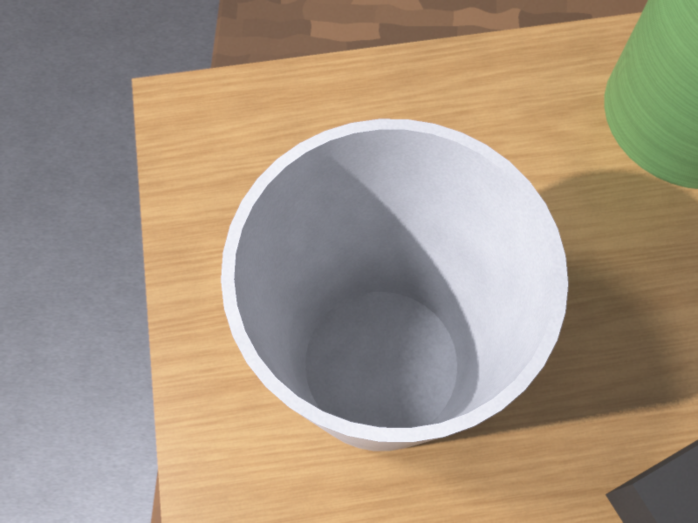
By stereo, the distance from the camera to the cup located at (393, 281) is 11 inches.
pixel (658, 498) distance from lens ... 9 inches
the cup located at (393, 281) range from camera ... 11 inches
